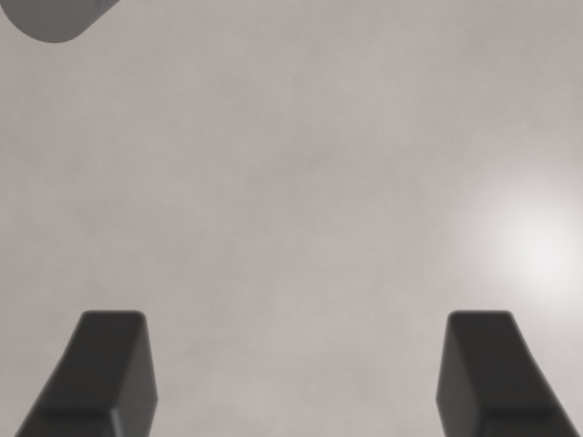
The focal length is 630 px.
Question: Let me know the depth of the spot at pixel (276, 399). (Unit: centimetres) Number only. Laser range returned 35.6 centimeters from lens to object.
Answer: 35.6

